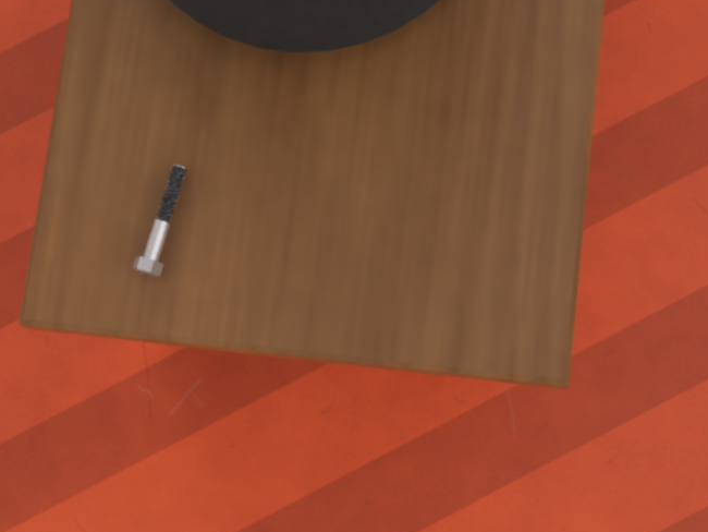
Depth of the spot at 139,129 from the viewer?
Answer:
About 11.8 inches from the camera.
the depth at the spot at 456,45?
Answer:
The camera is 11.7 inches from the spot at 456,45.
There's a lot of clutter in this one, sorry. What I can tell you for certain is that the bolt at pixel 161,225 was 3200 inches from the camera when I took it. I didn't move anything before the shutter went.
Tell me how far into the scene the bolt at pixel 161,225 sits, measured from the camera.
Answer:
It looks closer to 11.5 inches, so I'd double-check that 3200 inches.
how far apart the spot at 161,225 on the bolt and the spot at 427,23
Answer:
Just about 2.5 inches.
